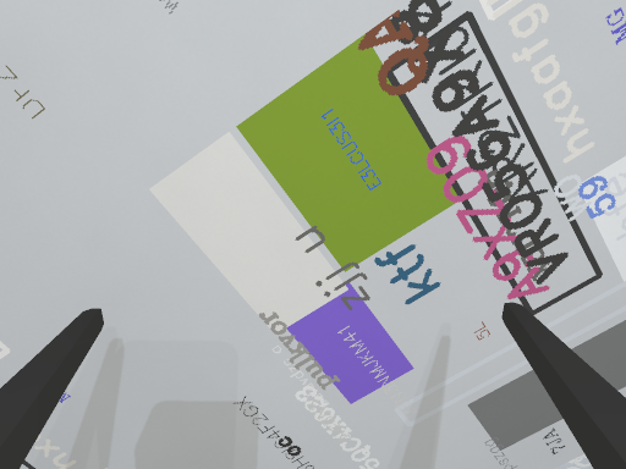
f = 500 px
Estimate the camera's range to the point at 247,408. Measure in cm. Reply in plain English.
Approximately 15.5 centimetres.
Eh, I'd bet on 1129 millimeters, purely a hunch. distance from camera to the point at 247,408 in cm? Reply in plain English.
The point at 247,408 sits about 15.5 centimetres away.
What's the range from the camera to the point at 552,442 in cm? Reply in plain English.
I'd say 16.7 centimetres.
